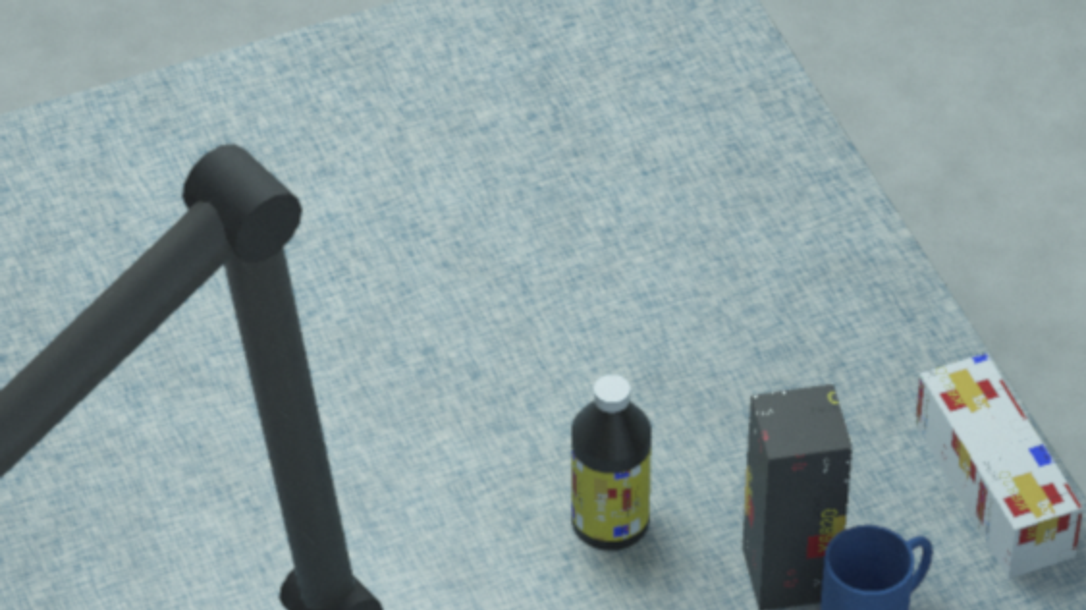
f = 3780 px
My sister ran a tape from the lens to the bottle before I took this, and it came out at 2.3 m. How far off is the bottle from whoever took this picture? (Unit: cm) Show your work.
Distance from the camera ≈ 230.0 cm, as given
Answer: 230.0 cm
